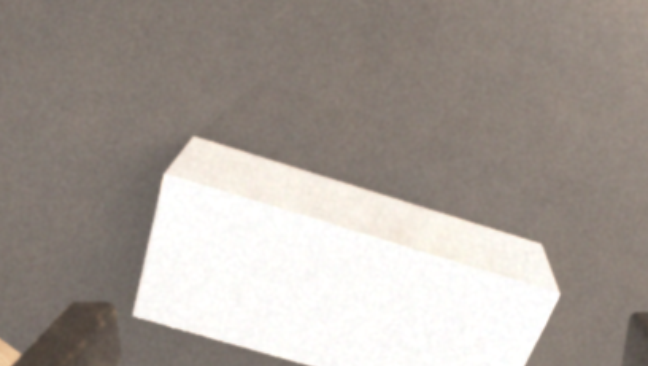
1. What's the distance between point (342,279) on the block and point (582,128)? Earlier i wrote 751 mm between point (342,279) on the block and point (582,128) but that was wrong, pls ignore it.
They're about 74 mm apart.
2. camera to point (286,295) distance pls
I'd estimate 180 mm.
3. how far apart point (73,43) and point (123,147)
It's about 29 mm.
